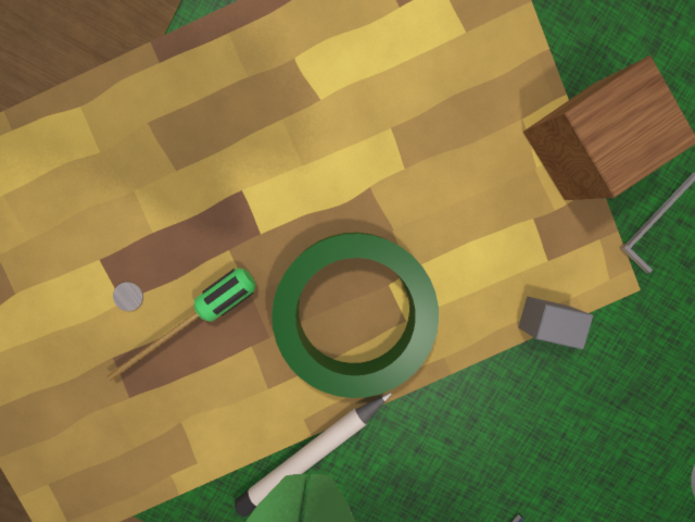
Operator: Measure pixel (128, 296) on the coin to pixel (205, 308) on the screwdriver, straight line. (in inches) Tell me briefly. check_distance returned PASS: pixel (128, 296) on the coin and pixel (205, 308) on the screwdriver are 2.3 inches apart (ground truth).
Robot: 2.3 inches
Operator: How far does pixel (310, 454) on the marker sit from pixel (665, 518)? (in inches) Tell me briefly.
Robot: Straight line: 10.5 inches.
